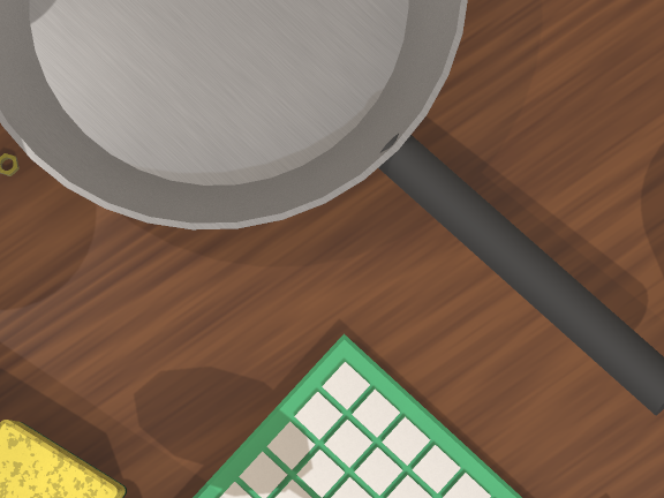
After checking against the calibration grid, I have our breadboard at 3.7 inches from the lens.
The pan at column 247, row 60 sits 36 inches from the camera.
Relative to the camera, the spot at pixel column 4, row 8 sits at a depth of 36 inches.
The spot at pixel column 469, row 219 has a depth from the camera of 34 inches.
